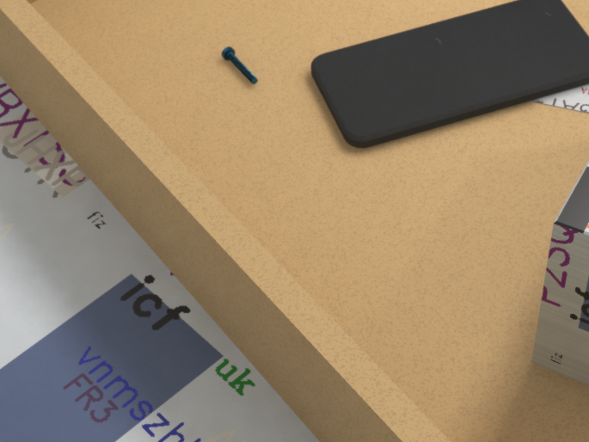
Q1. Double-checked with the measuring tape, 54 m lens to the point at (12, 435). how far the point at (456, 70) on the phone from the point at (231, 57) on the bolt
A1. 12.5 cm

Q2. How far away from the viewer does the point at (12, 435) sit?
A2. Roughly 54 cm. The 54 m figure must have the wrong number or unit.

